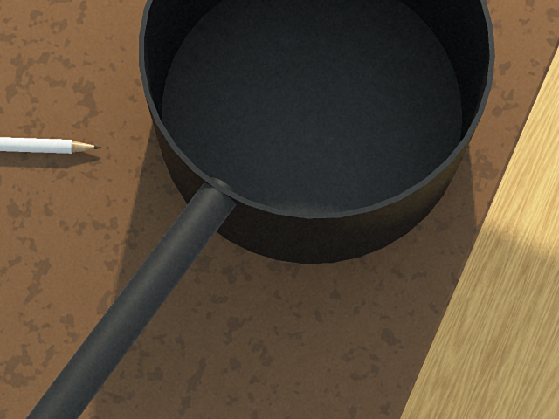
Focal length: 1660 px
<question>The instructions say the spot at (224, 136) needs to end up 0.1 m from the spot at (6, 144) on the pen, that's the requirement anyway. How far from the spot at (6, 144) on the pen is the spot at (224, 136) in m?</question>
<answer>about 0.135 m</answer>
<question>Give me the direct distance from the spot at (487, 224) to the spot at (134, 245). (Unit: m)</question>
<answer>about 0.83 m</answer>
